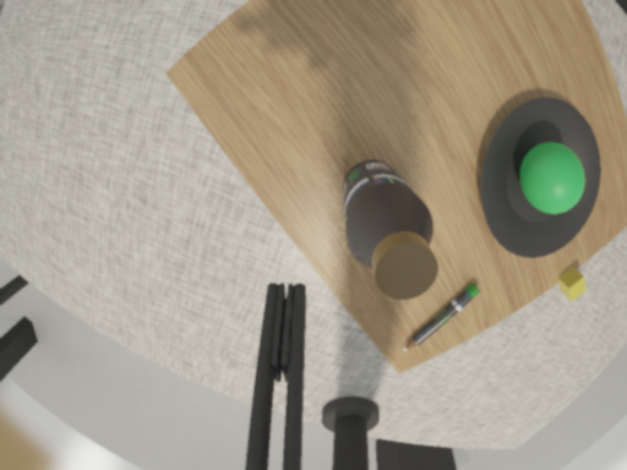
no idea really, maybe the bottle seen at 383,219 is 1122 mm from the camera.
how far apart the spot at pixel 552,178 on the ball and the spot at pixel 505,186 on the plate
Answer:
65 mm
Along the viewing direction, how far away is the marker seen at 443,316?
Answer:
311 mm
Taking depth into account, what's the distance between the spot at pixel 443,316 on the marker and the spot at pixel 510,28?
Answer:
315 mm
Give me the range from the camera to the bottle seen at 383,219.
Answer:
150 mm
